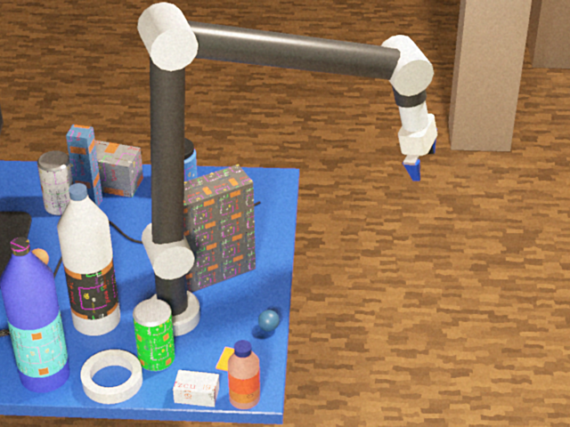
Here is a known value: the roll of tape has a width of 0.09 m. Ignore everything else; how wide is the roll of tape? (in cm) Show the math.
Real size = 9.0 cm (as stated)
No estimate is needed, so the answer is 9.0 cm.
